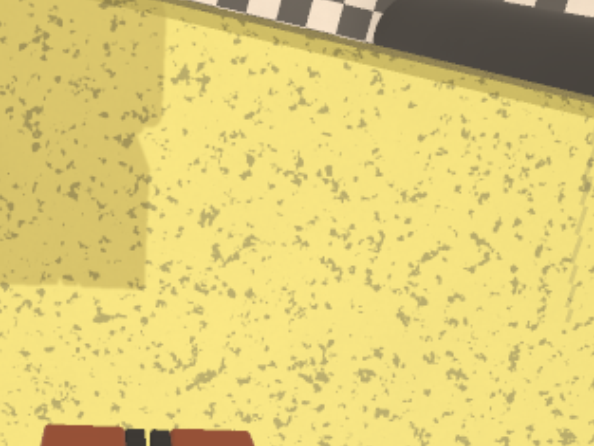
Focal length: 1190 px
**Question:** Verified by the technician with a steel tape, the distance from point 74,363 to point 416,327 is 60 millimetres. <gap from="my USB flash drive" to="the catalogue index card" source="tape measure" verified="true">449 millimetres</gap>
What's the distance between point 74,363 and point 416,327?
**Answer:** 60 millimetres.

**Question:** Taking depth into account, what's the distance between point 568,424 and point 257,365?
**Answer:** 57 millimetres.

